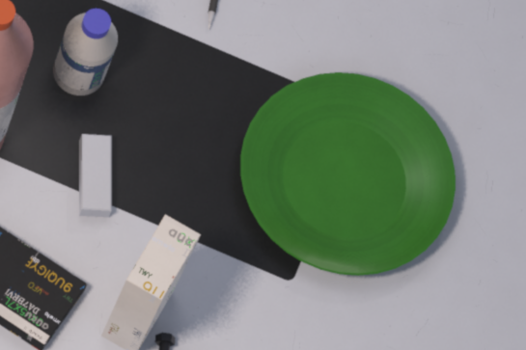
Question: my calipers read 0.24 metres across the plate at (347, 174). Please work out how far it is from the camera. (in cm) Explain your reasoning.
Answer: Physical span = 24.0 cm (given)
Edge pixels: (255, 115), (440, 231)
Apparent span = sqrt((440 - 255)^2 + (231 - 115)^2) = 218 px
Focal length: about 3730 px
Depth = focal length * physical span / apparent span = 3730 * 24.0 / 218 = 410.6 cm
